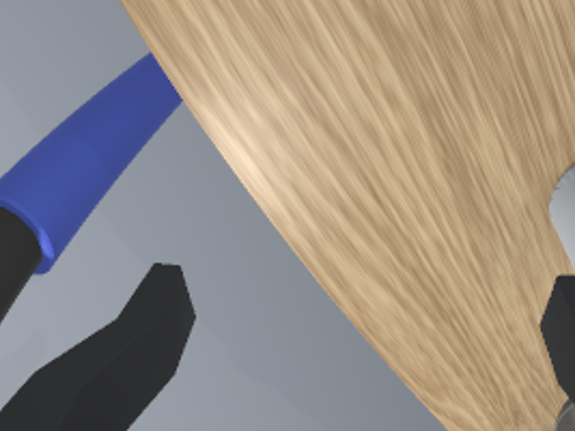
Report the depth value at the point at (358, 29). 24.5 centimetres
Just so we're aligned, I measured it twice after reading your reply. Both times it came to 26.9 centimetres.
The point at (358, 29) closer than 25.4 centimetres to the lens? No
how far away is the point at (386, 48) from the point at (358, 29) 2.2 centimetres
